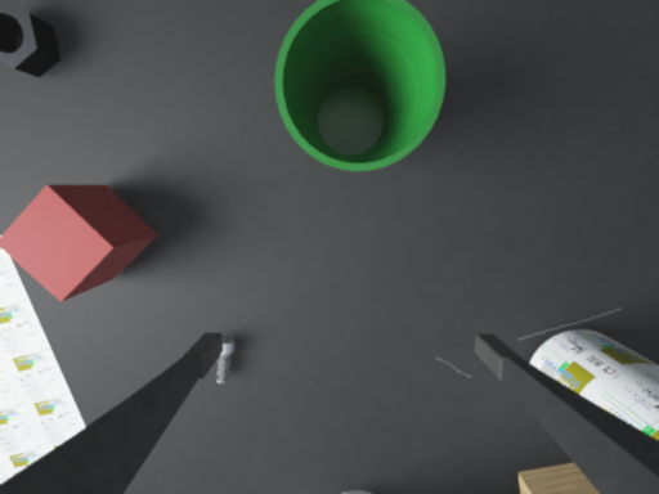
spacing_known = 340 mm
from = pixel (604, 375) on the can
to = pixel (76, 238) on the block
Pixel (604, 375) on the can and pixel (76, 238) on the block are 340 mm apart.
